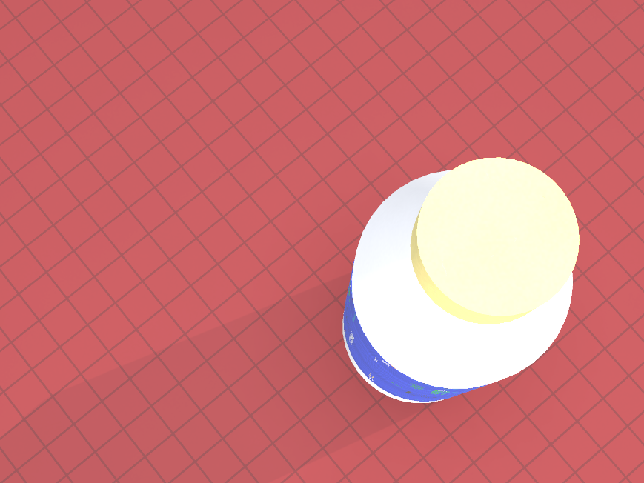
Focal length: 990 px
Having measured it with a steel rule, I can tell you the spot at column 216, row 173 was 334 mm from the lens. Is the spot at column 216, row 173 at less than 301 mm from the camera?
no

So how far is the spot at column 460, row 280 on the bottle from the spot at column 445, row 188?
18 mm

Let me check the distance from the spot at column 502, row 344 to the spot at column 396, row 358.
26 mm

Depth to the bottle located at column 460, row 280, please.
181 mm

